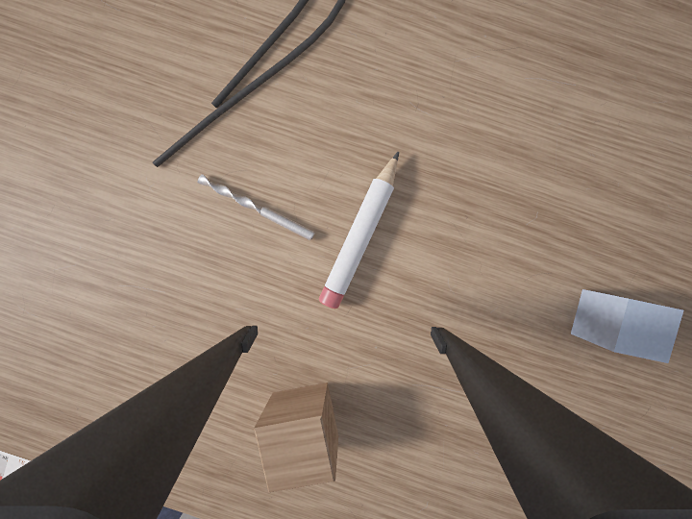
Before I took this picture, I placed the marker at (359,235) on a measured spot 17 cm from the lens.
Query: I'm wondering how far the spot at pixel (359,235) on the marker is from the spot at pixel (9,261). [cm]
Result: 24.1 cm
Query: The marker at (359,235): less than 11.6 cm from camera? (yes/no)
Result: no
